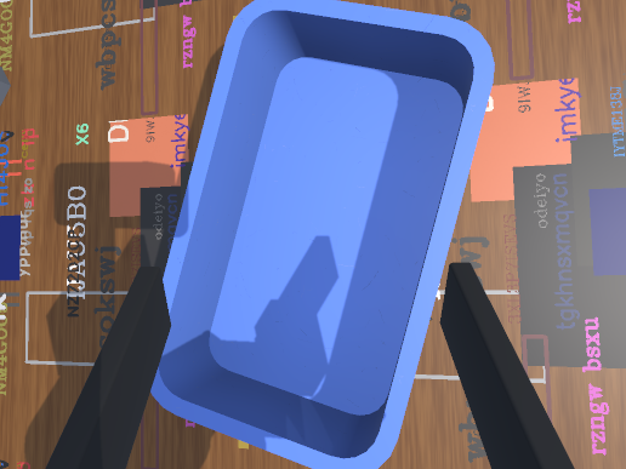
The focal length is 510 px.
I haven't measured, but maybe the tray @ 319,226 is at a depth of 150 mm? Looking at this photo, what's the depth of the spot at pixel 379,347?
196 mm
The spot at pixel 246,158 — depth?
199 mm
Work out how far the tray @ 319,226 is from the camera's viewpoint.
203 mm
